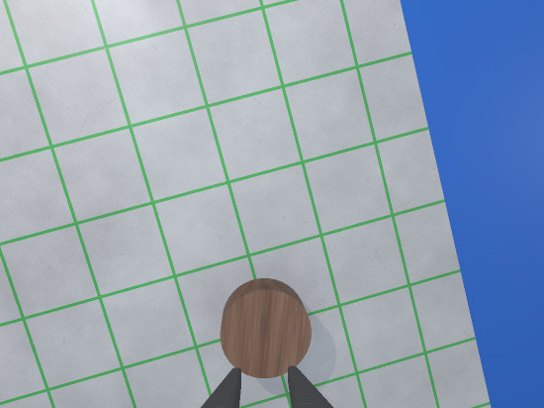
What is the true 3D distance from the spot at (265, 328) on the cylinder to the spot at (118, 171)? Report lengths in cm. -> 11.5
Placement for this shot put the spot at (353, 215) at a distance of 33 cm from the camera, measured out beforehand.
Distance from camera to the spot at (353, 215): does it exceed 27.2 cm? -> Yes.
